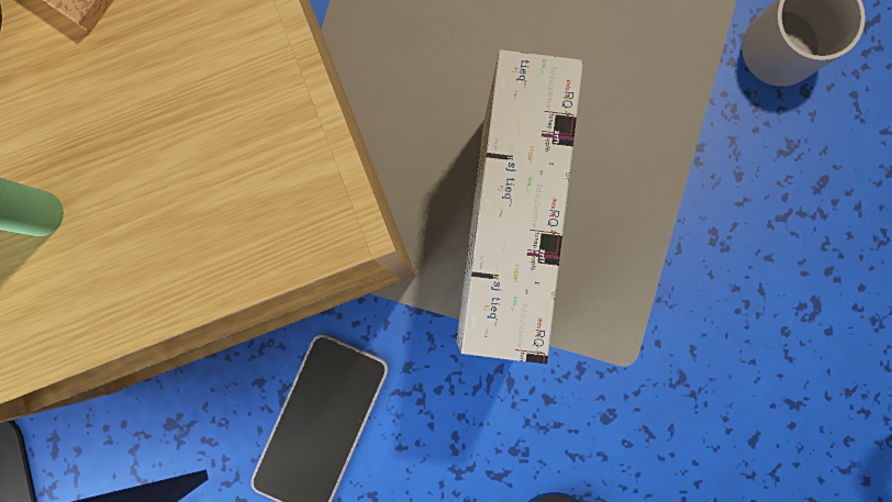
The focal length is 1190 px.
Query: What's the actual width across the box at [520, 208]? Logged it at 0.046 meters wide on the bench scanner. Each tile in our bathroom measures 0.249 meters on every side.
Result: 0.046 meters
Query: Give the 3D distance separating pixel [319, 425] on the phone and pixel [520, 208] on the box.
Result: 0.284 meters
